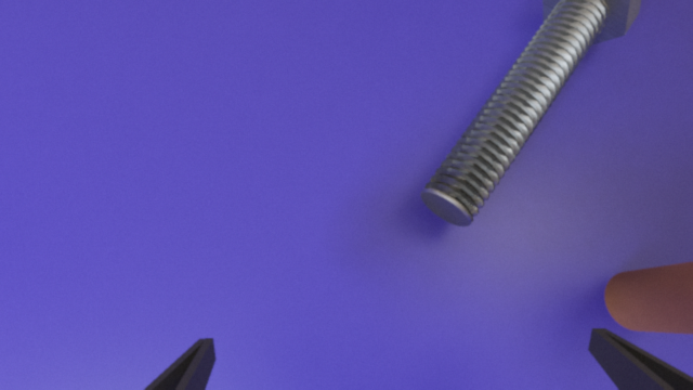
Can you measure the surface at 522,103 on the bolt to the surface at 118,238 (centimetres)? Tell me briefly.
Around 14.9 centimetres, point to point.
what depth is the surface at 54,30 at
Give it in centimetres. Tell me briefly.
Close to 16.9 centimetres.
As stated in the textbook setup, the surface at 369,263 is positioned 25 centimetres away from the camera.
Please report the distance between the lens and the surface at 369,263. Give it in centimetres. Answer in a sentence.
The stated value is 25 centimetres.
